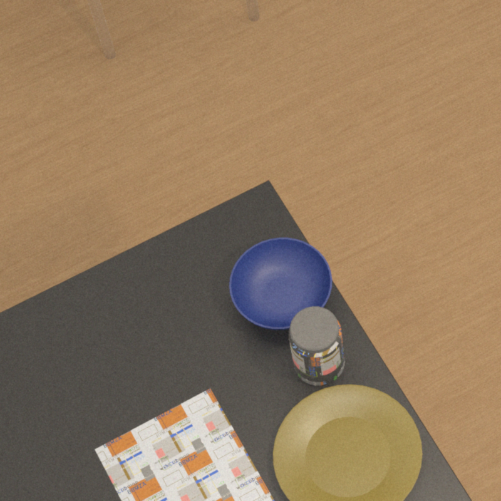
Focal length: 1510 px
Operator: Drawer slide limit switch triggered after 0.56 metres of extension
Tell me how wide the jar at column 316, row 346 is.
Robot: Around 0.08 metres across.
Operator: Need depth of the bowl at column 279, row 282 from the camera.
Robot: It's about 2.6 metres away.
